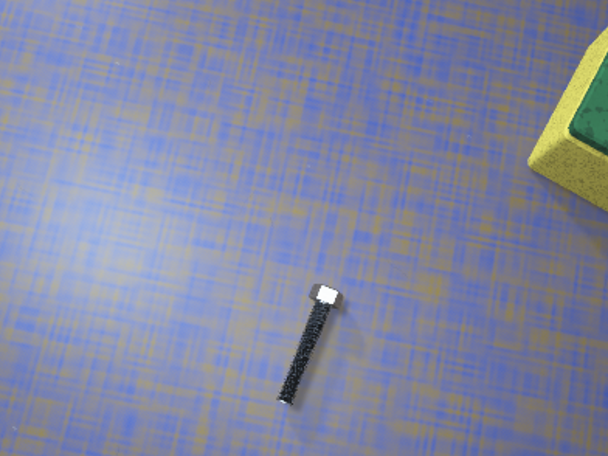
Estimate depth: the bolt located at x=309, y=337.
Roughly 21cm.
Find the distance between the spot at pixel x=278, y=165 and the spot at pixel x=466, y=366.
Roughly 12.5cm.
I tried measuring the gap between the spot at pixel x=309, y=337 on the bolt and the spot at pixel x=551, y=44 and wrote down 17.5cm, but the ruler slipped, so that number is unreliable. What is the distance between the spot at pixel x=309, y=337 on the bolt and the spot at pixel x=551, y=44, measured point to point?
Roughly 18.9cm.
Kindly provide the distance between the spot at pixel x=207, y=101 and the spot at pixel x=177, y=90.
Roughly 1.5cm.
